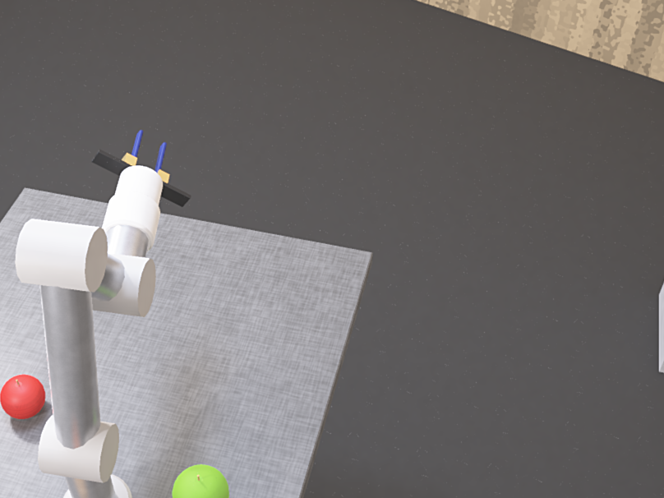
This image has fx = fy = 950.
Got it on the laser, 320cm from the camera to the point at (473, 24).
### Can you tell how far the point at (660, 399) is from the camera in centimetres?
215cm

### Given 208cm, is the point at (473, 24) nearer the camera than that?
no

